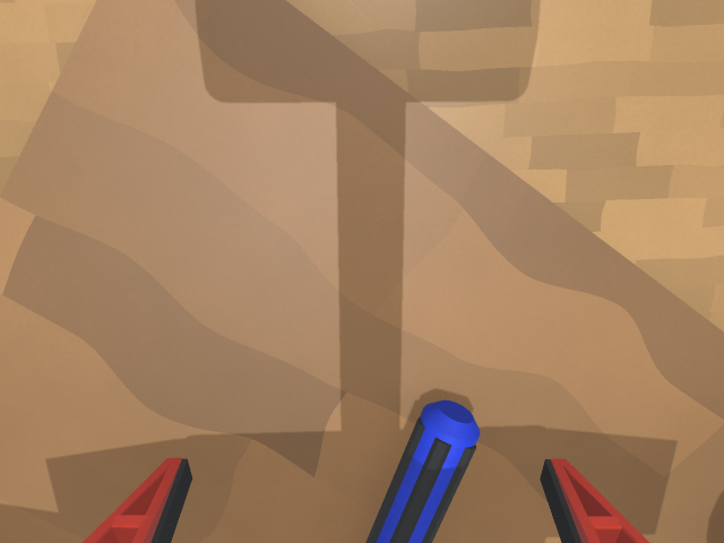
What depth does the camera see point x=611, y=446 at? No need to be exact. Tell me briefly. 15 cm from the camera.
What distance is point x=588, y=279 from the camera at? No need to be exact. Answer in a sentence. That's 13 cm.
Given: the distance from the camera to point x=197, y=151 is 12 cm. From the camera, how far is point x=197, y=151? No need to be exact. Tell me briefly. Based on your figure, 12 cm.
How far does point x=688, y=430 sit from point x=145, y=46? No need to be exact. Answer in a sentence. I get 18 cm.
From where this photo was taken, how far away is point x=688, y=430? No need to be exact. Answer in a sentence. It's 15 cm away.
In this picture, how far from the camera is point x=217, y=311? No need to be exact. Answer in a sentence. The depth is 13 cm.
